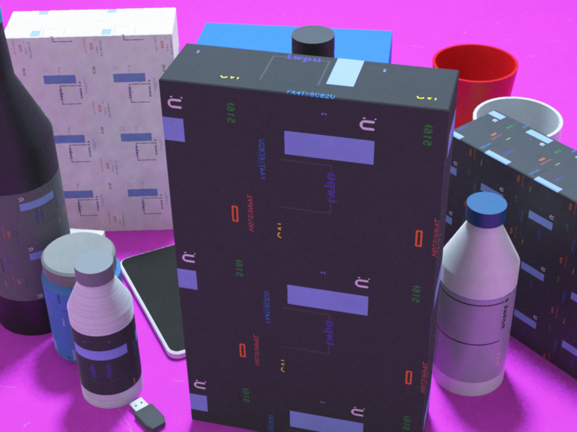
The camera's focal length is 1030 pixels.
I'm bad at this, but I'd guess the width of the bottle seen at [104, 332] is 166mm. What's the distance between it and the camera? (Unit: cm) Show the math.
Actual span ≈ 4.9 cm
Opposite edges: (72, 334), (135, 323)
Span in the image = √((135 − 72)² + (334 − 323)²) = 64 px
Depth = focal length × actual span / span in the image = 1030 × 4.9 / 64 = 78.9 cm
